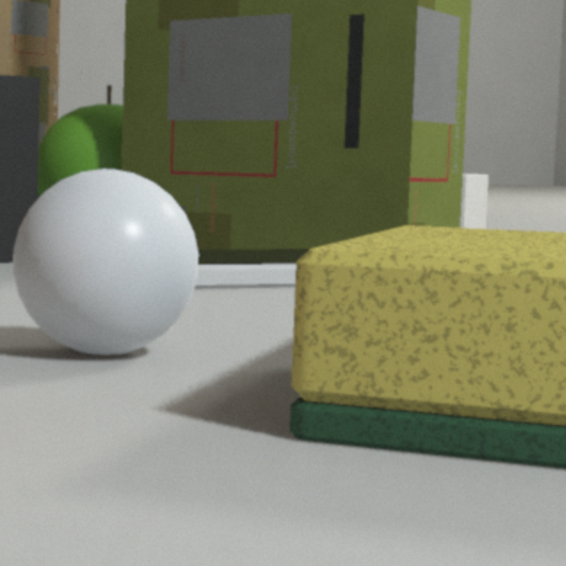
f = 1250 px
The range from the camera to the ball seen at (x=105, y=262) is 25 cm.
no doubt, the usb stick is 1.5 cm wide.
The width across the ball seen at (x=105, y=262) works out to 4 cm.
